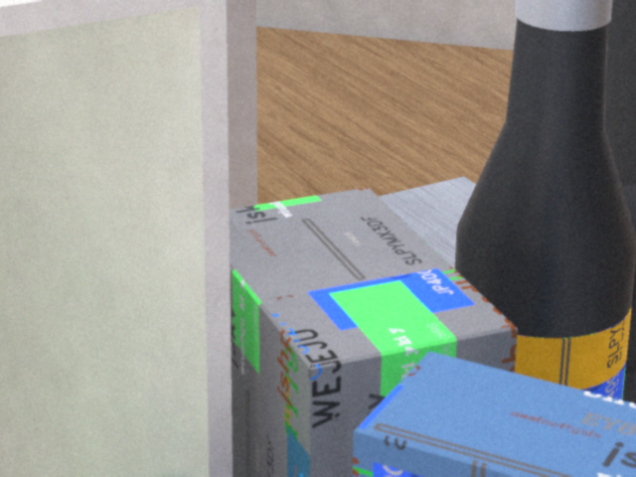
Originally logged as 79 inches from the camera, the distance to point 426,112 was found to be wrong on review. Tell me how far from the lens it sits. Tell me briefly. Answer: Approximately 138 inches.
